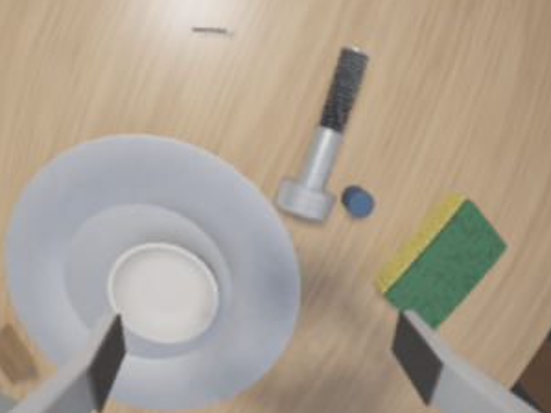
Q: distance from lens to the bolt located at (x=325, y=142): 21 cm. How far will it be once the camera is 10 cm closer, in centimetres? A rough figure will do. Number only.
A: 11
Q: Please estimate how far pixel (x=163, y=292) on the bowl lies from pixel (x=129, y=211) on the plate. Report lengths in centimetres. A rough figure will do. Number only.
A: 6
